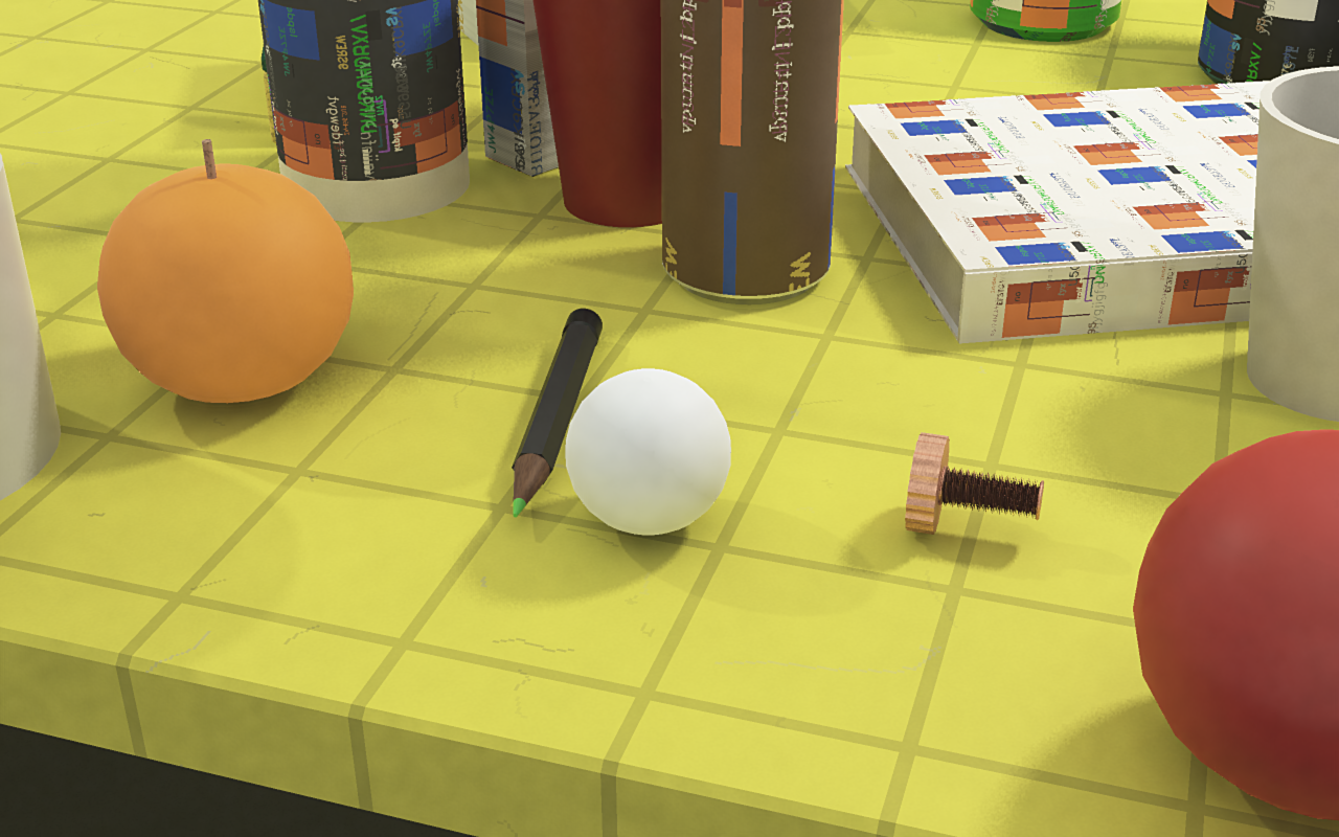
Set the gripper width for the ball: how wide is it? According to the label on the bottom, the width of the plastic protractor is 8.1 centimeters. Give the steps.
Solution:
Depth ≈ 39.5 cm
Opposite edges: (566, 452), (730, 452)
Size in pixels = 730 − 566 = 164 px
Focal length ≈ 1690 px
Actual size = depth × size in pixels ÷ focal length = 39.5 × 164 ÷ 1690 = 3.8 cm
